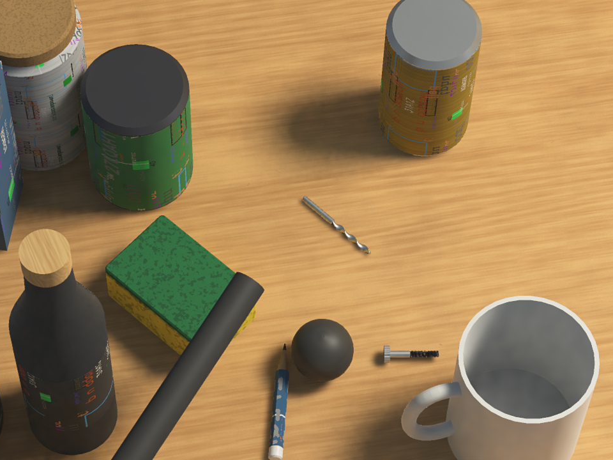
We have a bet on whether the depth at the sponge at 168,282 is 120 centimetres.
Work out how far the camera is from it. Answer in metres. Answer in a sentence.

It's roughly 1.48 meters from the lens.

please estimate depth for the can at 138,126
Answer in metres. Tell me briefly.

About 1.46 meters from the camera.

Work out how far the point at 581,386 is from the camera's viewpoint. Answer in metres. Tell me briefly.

Maybe 1.44 meters.

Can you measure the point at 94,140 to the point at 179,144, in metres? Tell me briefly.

Approximately 0.06 meters.

